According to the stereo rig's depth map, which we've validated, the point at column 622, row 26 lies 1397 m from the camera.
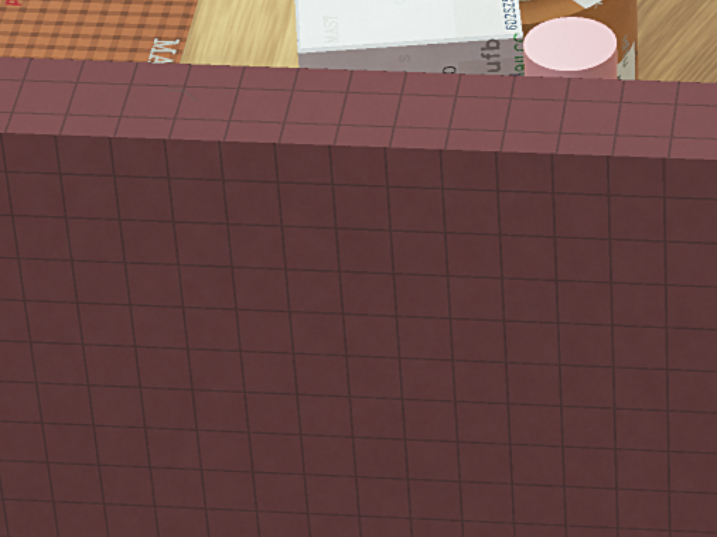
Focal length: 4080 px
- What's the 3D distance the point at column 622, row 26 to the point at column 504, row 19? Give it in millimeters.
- 388 mm
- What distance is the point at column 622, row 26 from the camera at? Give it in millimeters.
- That 1397 m doesn't fit this picture. I'd estimate 1397 mm.
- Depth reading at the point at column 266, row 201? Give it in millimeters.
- 636 mm
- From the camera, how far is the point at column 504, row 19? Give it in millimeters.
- 1014 mm
